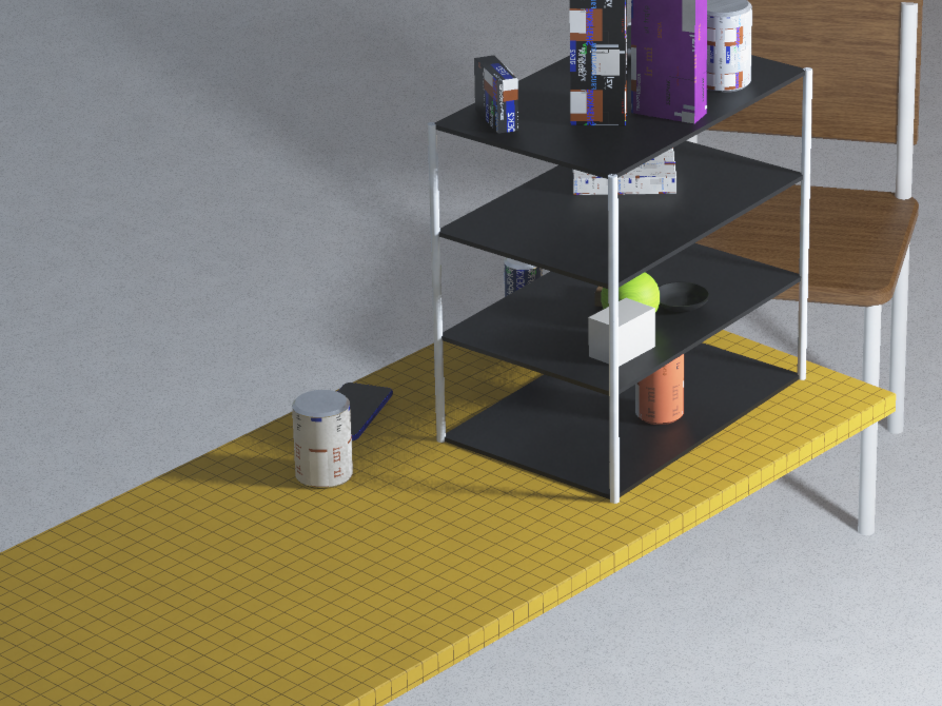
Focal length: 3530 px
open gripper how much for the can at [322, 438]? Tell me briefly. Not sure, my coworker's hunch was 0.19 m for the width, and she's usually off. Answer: The span of the can at [322, 438] from edge to edge is 0.07 m.
